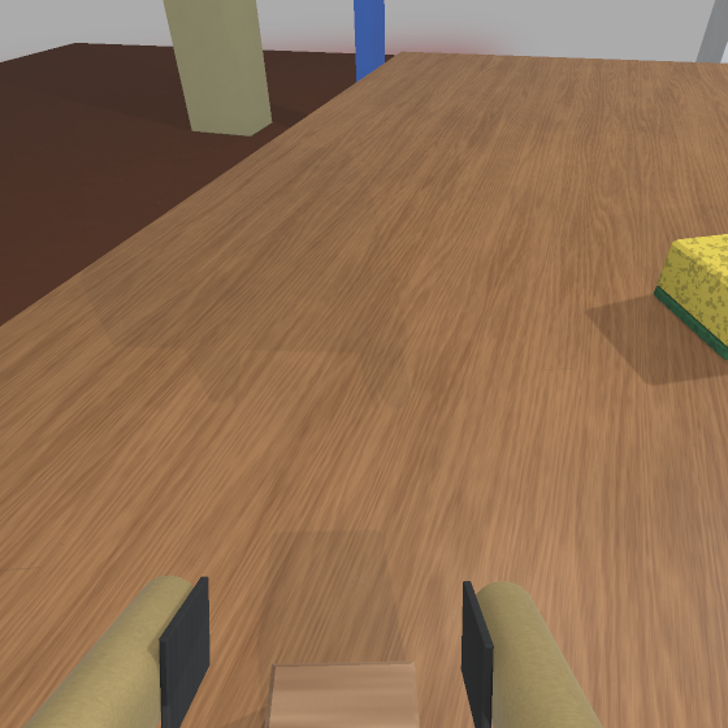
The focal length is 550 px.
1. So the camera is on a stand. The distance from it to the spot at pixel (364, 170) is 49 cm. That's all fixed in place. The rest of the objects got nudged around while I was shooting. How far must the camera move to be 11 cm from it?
It works out to 38 cm.
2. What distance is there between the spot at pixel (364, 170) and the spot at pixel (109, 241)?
As the crow flies, the spot at pixel (364, 170) to the spot at pixel (109, 241) is 171.6 cm.
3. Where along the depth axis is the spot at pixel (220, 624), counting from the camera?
Measured from the camera, the spot at pixel (220, 624) is 18.1 cm away.
